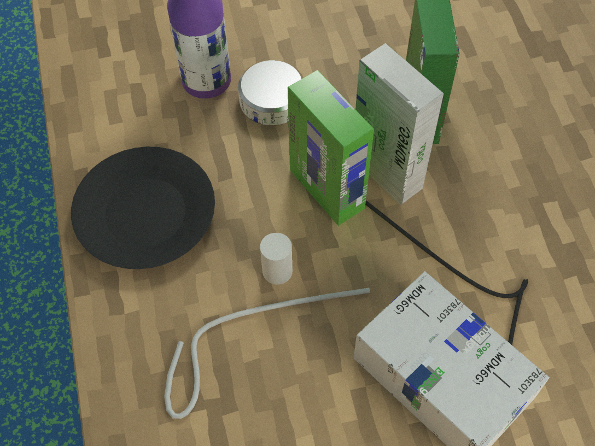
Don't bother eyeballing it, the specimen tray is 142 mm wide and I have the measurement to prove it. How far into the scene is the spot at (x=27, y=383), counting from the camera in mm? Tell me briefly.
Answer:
Roughly 1597 mm from the viewpoint.
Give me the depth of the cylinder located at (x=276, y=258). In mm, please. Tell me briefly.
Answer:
About 931 mm.
